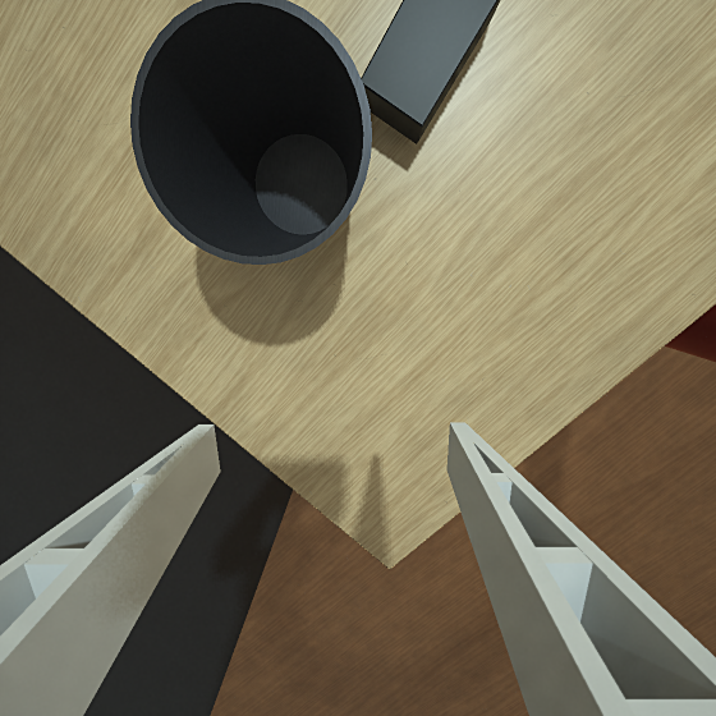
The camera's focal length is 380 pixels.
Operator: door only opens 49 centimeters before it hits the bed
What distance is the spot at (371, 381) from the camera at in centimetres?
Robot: 25.7
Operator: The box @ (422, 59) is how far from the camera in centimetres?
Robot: 18.2
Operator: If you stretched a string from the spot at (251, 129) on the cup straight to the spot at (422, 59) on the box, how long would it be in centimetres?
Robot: 9
